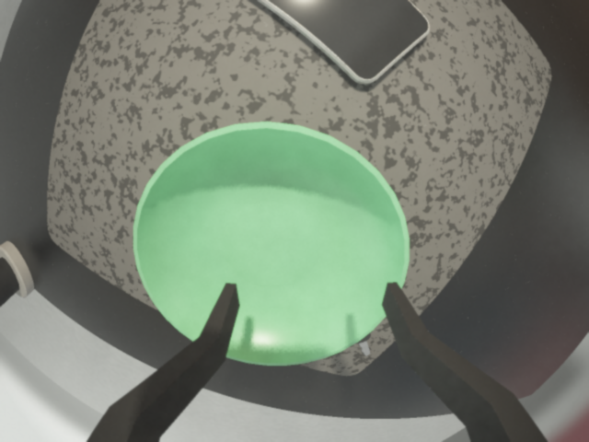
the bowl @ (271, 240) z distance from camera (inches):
6.8
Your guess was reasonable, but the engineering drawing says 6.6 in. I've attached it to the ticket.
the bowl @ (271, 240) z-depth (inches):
6.6
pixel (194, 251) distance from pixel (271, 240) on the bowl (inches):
2.2
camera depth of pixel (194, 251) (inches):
6.5
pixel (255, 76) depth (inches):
5.1
